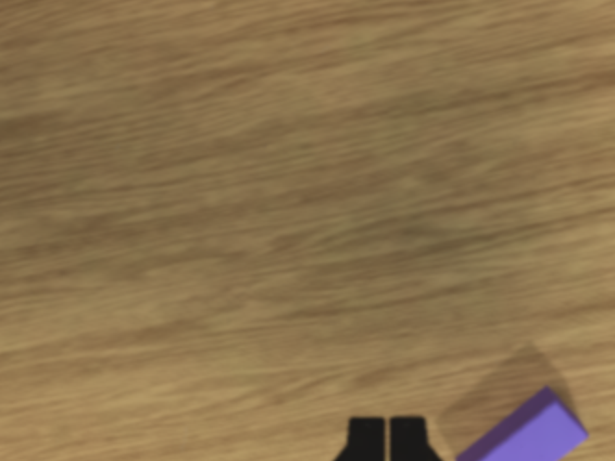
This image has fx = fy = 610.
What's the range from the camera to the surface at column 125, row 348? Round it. About 33 cm.
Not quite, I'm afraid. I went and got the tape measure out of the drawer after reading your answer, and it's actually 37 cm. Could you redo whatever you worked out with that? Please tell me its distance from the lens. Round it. 37 cm.
